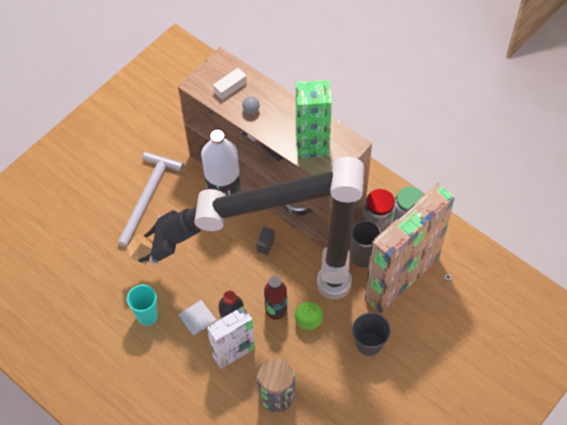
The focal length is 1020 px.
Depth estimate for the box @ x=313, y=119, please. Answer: 2.26 metres
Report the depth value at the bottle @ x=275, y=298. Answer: 2.43 metres
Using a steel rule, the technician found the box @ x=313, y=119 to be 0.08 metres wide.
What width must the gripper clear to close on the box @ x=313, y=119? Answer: 0.08 metres
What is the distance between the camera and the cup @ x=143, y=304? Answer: 2.64 metres
